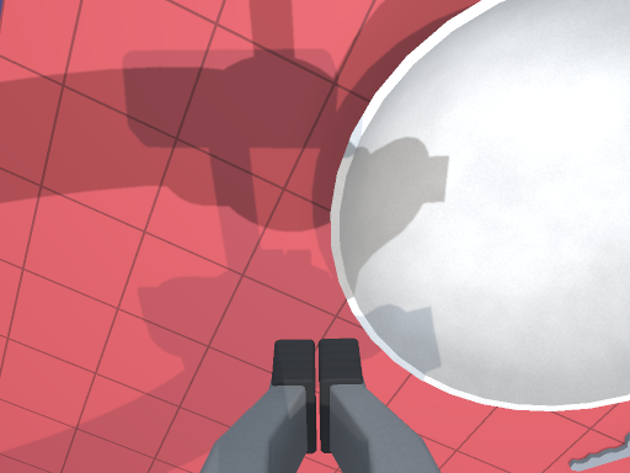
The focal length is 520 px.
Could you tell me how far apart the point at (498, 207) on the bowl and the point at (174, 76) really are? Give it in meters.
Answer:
0.142
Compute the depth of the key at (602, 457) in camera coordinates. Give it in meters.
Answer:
0.276
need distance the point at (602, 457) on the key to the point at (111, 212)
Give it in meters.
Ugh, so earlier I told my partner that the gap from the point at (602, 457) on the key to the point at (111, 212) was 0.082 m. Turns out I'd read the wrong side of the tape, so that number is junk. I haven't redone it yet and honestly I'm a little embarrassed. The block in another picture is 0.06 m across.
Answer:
0.282
